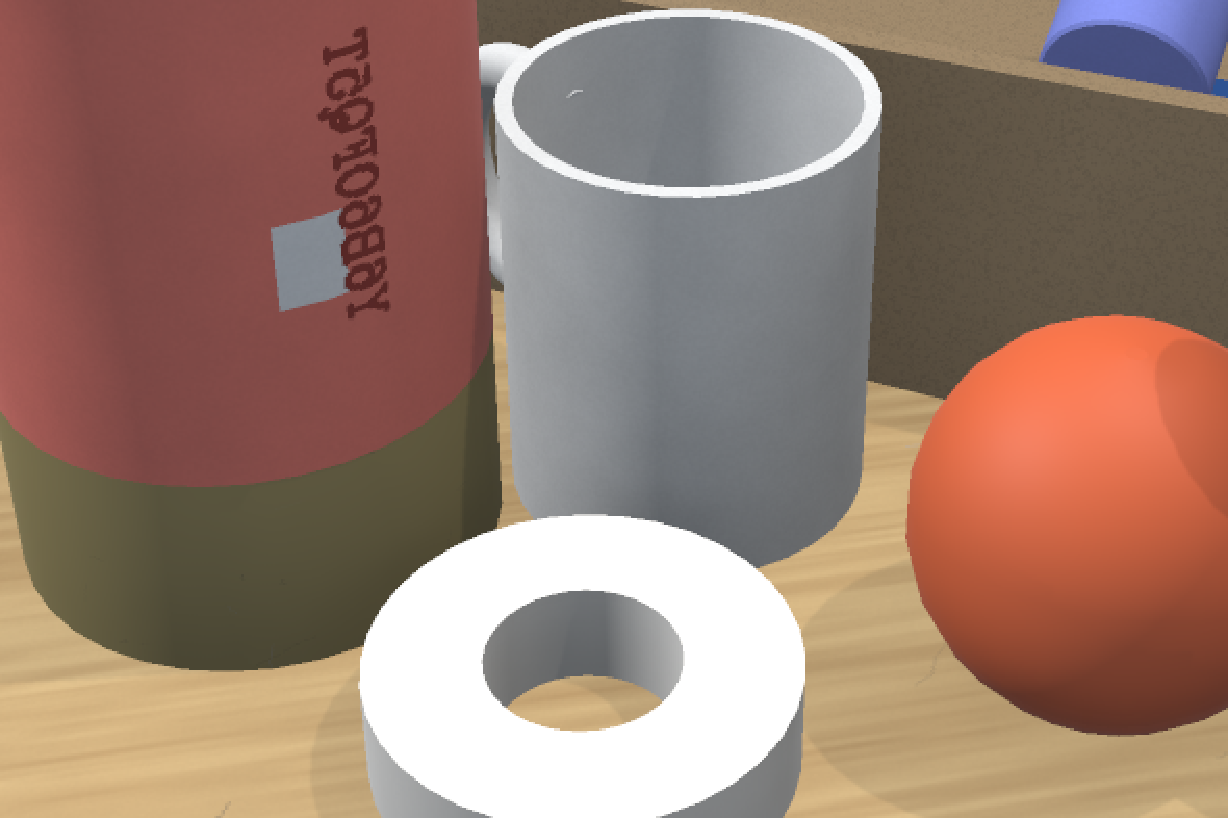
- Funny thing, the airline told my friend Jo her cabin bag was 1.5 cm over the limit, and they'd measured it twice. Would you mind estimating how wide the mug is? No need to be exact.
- 6 cm
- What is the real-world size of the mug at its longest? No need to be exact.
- 10 cm
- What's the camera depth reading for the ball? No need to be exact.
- 32 cm
